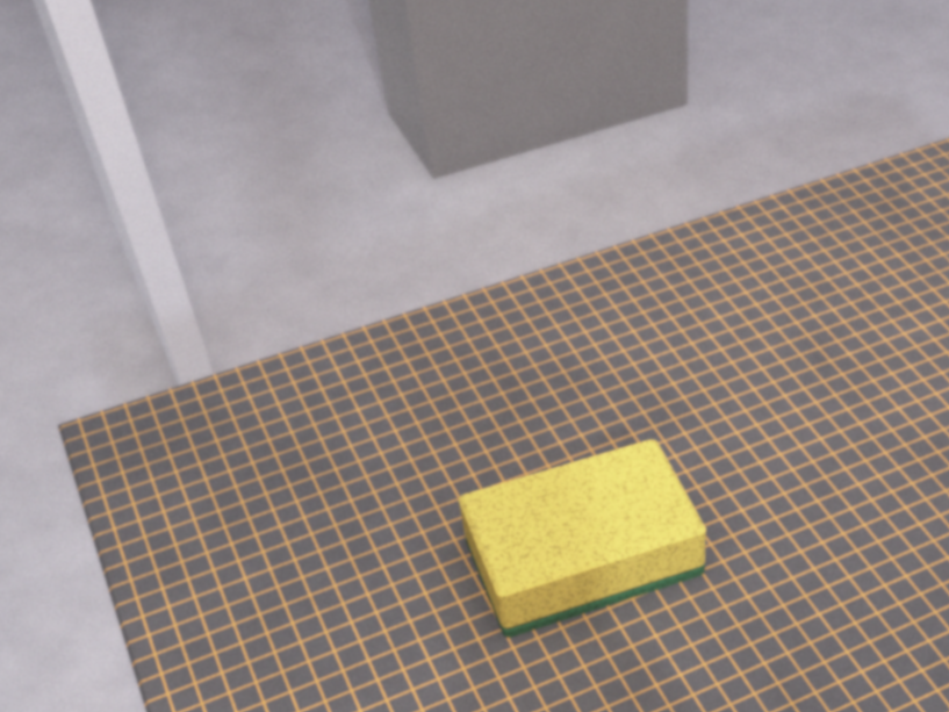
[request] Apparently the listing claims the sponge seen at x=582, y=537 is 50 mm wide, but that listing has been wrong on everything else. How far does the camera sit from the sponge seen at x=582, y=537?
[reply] Roughly 590 mm.
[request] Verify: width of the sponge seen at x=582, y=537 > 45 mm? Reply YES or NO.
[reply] YES.
